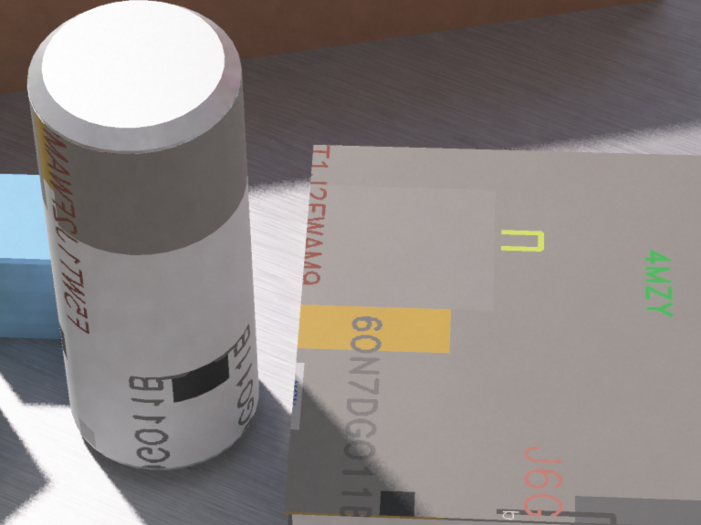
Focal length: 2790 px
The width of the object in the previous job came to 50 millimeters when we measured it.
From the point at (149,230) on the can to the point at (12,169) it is 165 millimeters.
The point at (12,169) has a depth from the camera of 846 millimeters.
